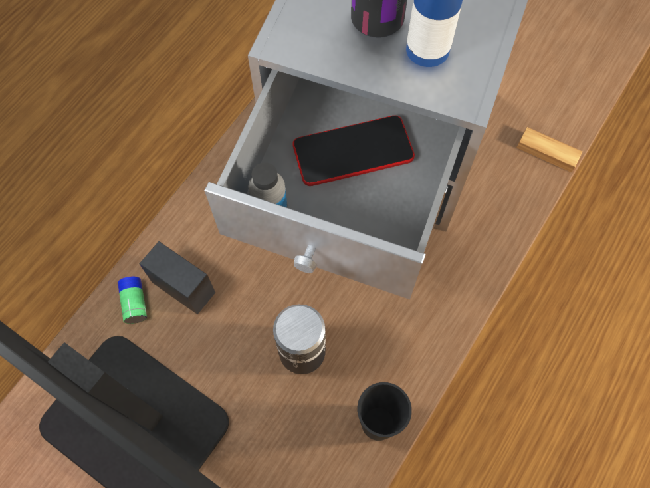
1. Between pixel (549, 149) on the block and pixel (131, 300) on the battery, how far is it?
My estimate is 26.6 inches.
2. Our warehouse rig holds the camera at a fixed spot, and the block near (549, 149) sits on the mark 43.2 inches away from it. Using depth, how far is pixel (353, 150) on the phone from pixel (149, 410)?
I get 16.9 inches.
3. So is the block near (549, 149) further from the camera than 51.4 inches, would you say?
No.
